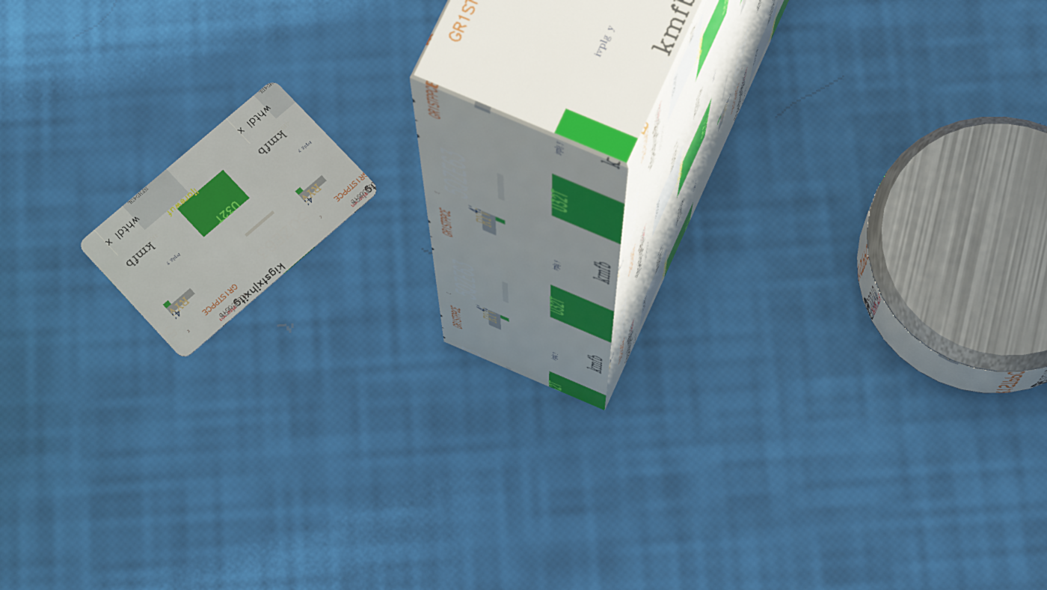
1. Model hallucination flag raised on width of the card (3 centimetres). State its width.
About 5.4 centimetres across.
